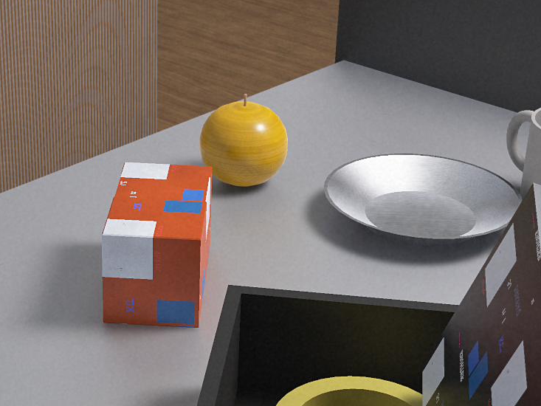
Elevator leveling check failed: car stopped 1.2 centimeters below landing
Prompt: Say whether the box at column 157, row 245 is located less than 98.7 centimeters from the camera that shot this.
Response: Yes

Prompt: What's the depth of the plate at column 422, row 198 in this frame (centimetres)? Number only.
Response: 108.2

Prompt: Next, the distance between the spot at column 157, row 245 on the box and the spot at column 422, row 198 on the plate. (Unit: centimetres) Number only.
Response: 31.1

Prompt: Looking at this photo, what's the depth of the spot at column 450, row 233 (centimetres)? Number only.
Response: 102.3

